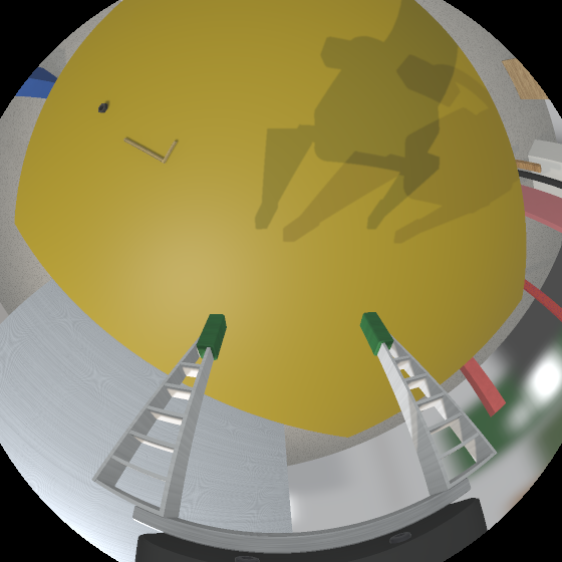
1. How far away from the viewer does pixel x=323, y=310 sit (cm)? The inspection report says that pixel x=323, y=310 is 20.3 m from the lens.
About 20.3 cm, going by the photo. Is 20.3 m a typo?
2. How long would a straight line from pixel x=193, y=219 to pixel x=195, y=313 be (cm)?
~9.8 cm
